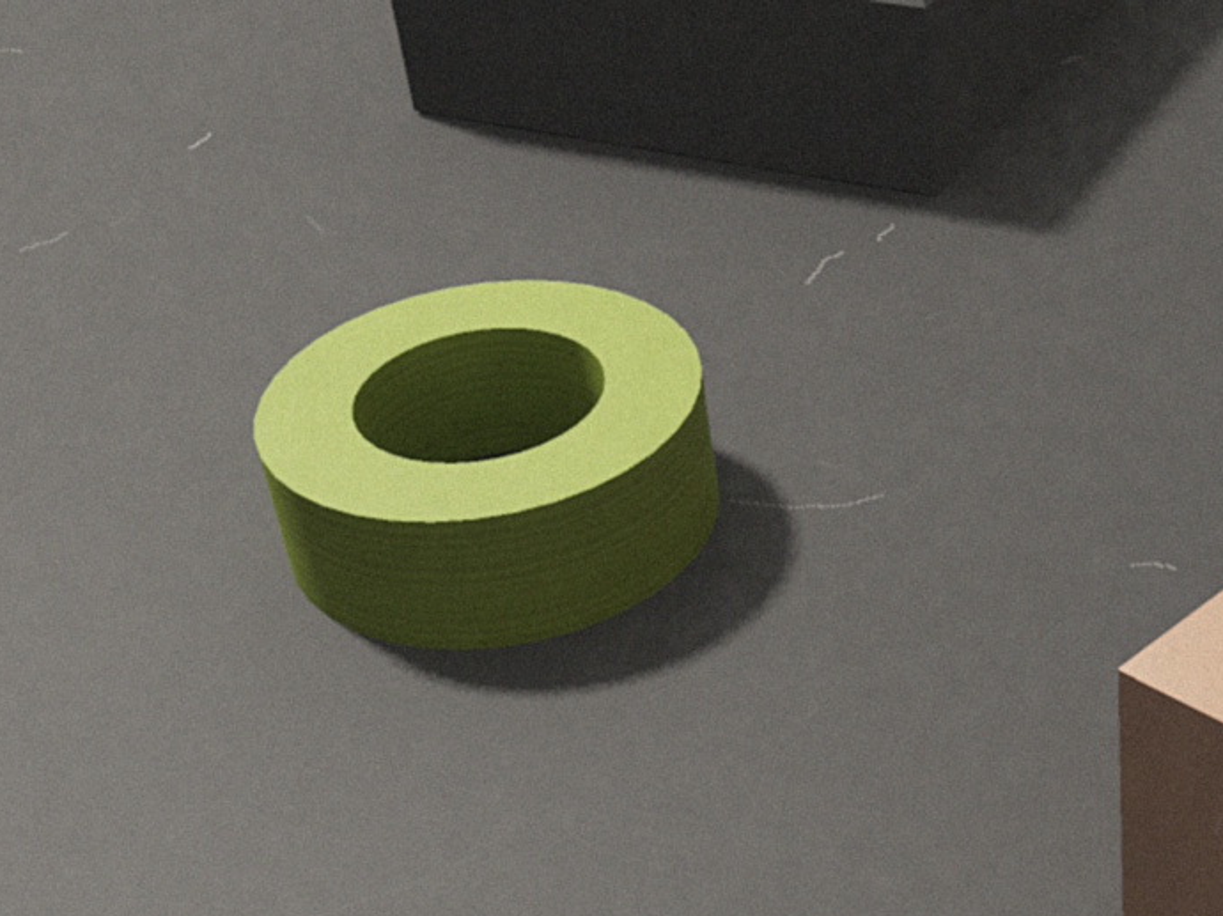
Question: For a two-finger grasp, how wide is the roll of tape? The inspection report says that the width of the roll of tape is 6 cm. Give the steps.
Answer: Actual span = 6.0 cm (your figure)
So the width is 6.0 cm.
